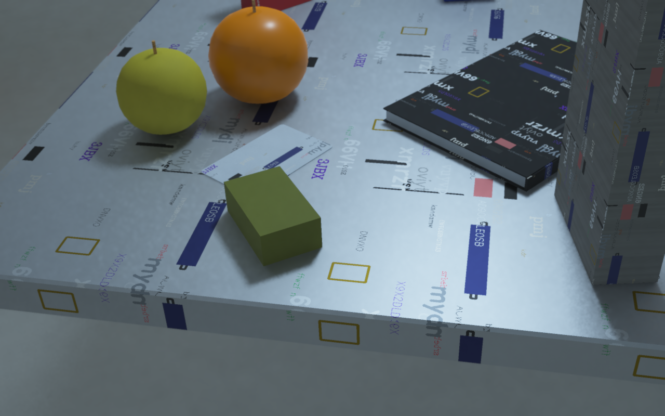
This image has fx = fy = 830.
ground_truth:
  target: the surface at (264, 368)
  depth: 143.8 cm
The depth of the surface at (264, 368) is 143.8 cm.
